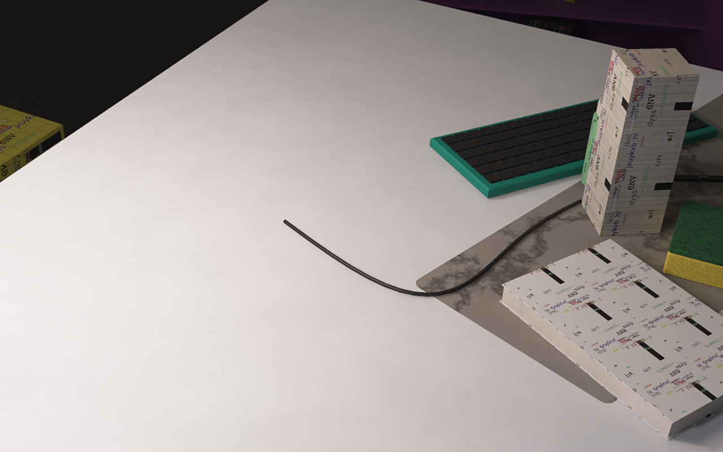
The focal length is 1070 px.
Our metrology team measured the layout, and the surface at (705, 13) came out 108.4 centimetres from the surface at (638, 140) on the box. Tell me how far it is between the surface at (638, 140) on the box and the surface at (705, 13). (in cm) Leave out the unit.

108.4

